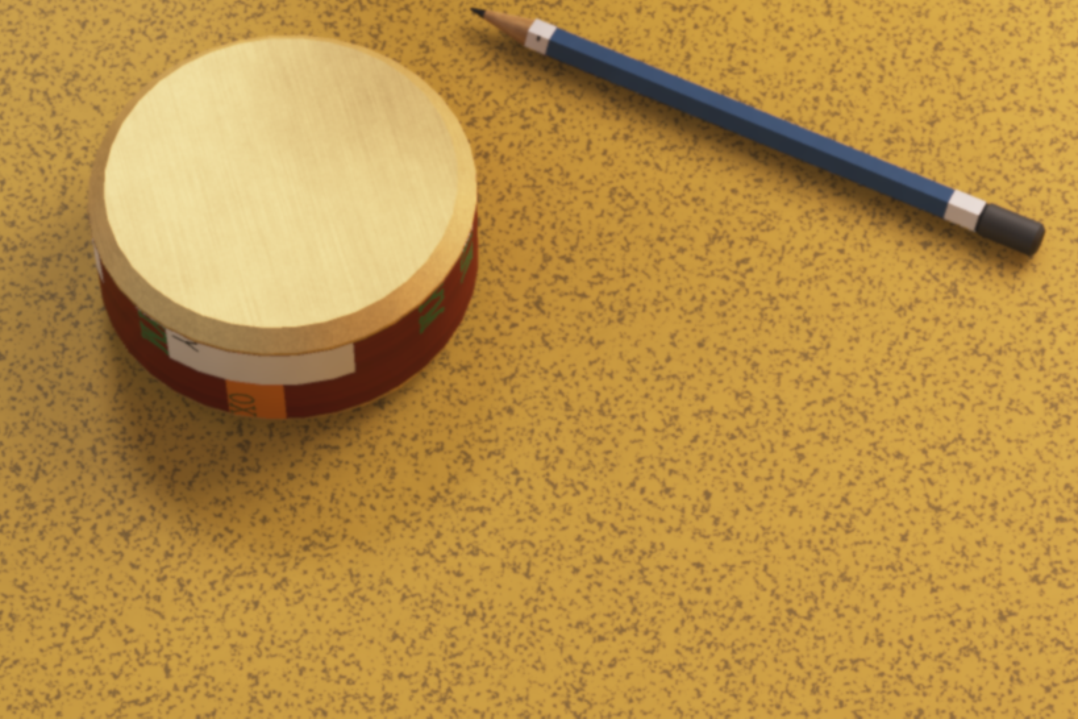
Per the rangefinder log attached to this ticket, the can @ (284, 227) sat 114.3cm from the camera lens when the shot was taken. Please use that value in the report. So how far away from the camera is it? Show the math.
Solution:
Depth = 114.3 cm, as given
There's nothing to calculate: the depth is 114.3 cm.
